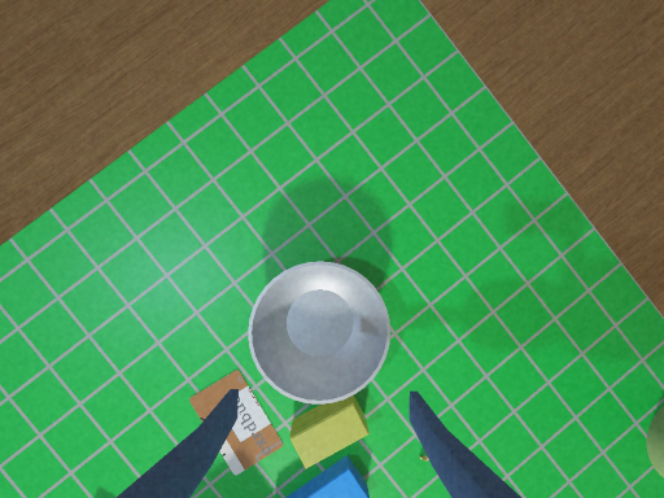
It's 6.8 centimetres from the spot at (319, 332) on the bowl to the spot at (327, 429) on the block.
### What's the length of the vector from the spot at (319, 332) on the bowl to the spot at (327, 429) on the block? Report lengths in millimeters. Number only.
68

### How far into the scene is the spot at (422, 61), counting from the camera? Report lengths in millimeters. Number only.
239

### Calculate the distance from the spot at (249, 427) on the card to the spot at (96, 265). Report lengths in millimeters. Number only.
176

